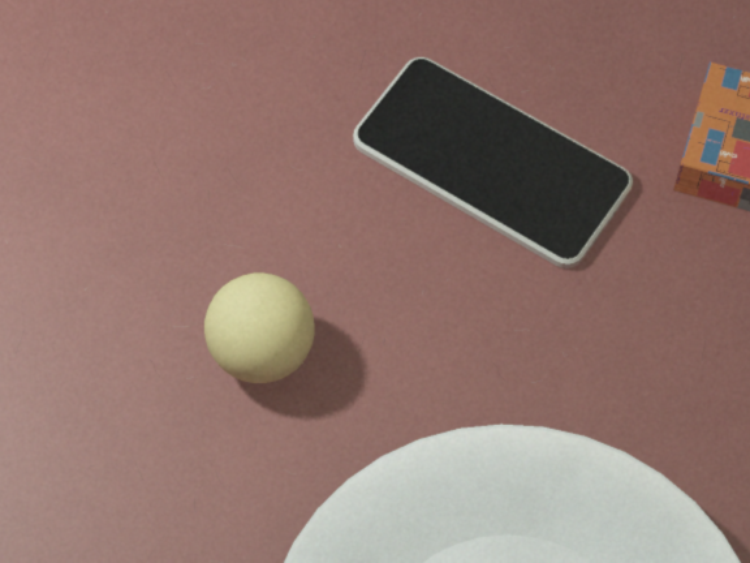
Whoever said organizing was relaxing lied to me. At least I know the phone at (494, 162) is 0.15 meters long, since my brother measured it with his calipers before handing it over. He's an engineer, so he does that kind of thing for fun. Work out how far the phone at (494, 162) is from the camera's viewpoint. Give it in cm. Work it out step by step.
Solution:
Physical size = 15.0 cm (as stated)
Endpoints: (382, 96), (606, 226)
Size in the image = sqrt((606 - 382)^2 + (226 - 96)^2) = 259 px
Focal length: about 2100 px
Depth = focal length * physical size / size in the image = 2100 * 15.0 / 259 = 121.6 cm
